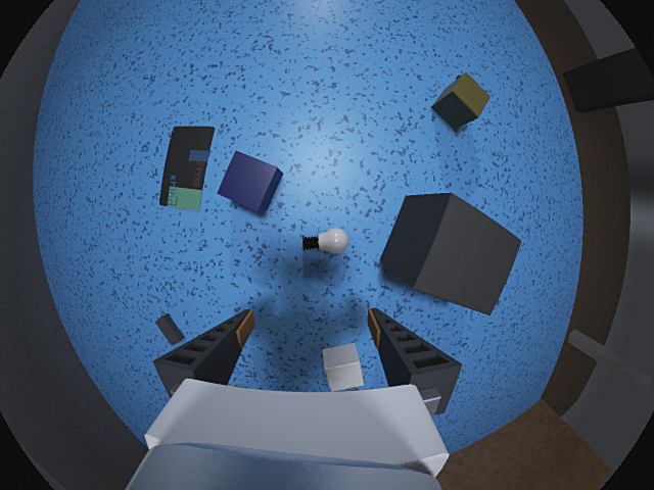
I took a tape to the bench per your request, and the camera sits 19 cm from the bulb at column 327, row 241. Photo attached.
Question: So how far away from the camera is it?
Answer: The bulb at column 327, row 241 sits 19 cm from the camera.

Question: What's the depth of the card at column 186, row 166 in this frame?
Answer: The camera is separated from the card at column 186, row 166 by 18.9 cm.

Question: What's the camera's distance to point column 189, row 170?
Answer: The distance from the camera to point column 189, row 170 is 19 cm.

